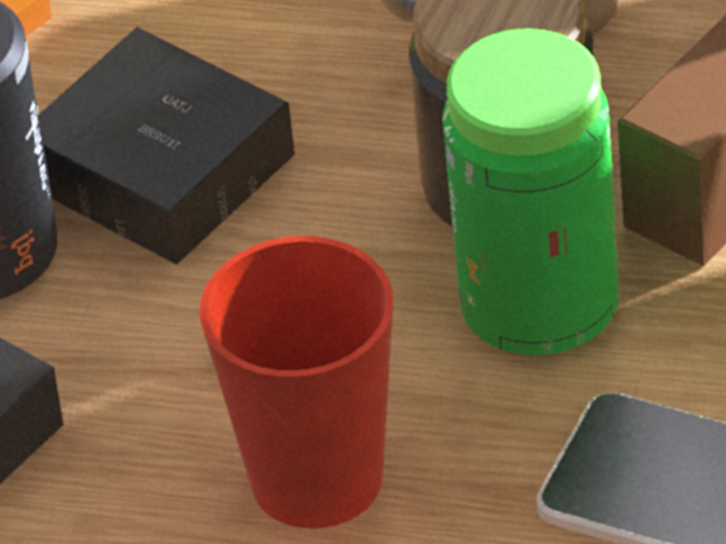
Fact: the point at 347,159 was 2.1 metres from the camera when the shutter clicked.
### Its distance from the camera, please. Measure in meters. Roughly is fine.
The camera is separated from the point at 347,159 by 2.1 metres.

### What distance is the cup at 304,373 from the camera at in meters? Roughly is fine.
The distance between the lens and the cup at 304,373 is 1.9 metres.

